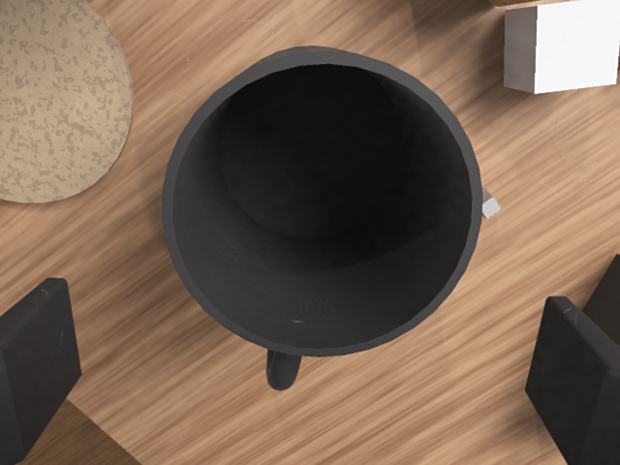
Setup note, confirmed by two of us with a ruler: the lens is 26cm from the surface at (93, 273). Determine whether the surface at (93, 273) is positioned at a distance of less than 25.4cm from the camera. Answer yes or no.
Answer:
no
